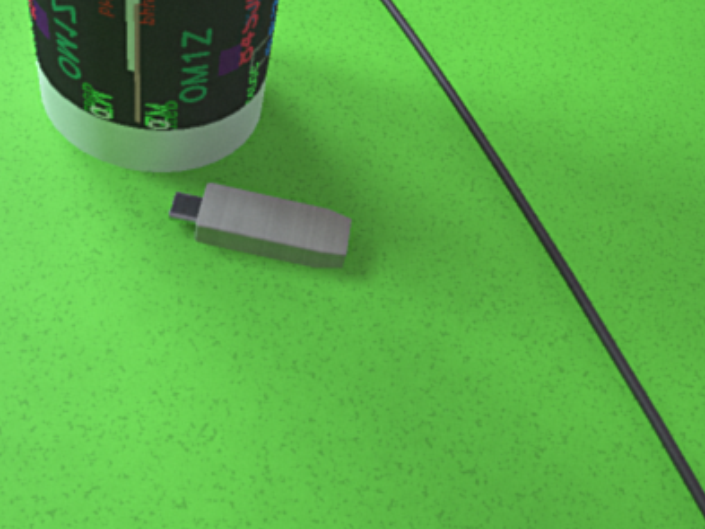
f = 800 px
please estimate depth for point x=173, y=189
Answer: about 0.202m
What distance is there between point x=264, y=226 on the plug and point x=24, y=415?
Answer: about 0.067m
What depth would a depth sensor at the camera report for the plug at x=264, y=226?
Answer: about 0.192m
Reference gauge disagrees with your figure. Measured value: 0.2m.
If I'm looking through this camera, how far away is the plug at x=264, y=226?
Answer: 0.2m
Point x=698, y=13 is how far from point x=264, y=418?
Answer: about 0.24m
